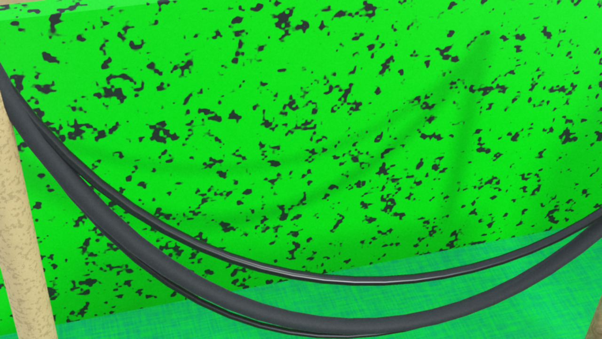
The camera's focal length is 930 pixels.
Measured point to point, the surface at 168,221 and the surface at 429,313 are 250 mm apart.
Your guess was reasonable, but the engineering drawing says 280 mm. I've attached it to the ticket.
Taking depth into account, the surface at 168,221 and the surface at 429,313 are 280 mm apart.
